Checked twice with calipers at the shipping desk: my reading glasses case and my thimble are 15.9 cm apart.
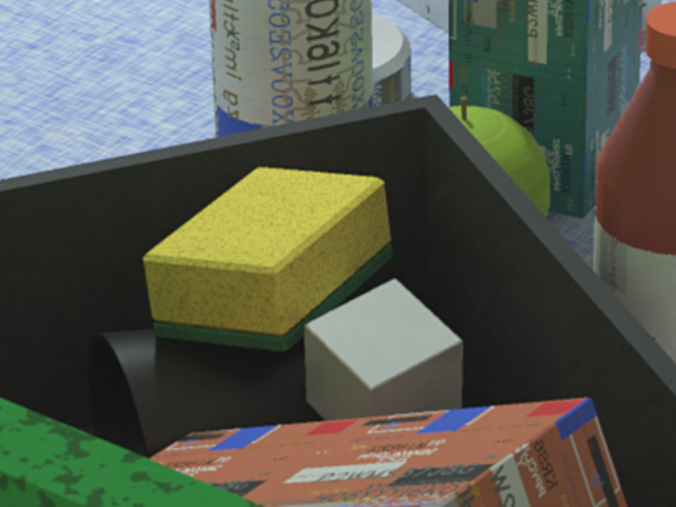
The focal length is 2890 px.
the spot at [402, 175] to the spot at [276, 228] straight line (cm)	11.5
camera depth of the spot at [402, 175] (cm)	118.5
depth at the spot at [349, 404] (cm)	105.3
